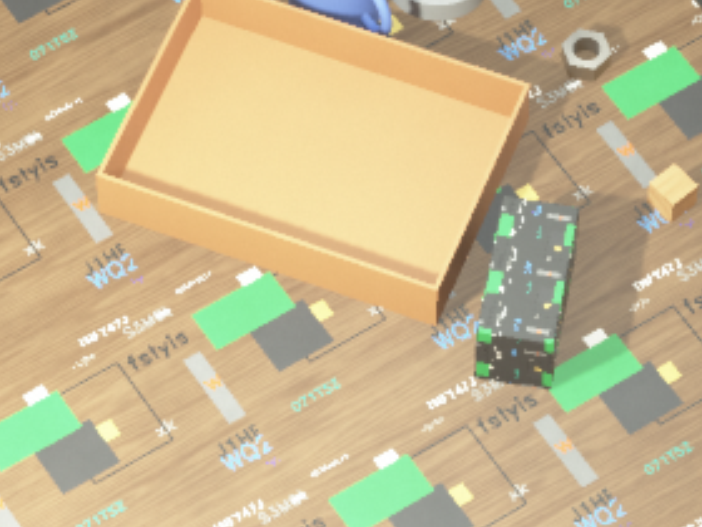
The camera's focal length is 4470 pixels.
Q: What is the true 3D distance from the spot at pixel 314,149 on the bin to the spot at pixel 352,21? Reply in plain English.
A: About 0.12 m apart.
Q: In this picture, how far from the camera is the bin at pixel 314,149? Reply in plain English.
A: The bin at pixel 314,149 sits about 3.84 m away.
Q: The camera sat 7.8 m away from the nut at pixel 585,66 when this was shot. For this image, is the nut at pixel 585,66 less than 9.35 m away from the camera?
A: yes
